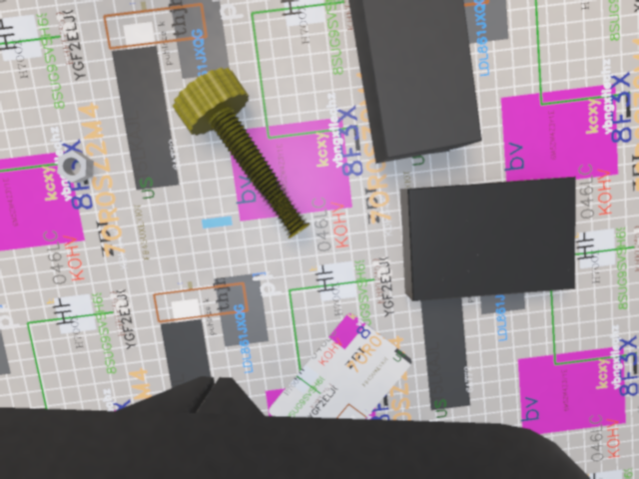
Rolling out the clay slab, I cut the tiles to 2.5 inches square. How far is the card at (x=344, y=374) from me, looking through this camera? About 10 inches.
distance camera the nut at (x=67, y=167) About 9.1 inches.
